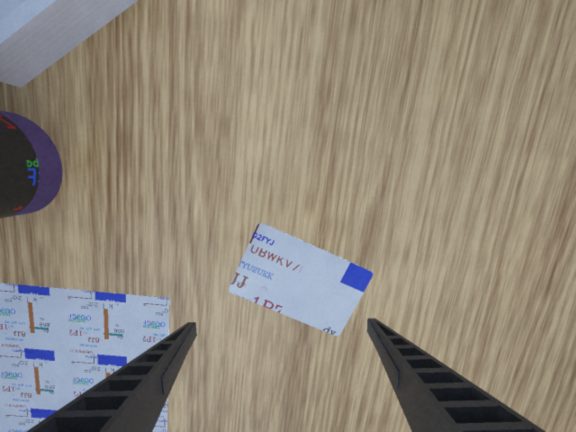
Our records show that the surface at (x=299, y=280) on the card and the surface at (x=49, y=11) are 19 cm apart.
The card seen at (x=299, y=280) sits 16.7 cm from the camera.
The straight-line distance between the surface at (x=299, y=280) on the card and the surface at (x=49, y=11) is 19 cm.
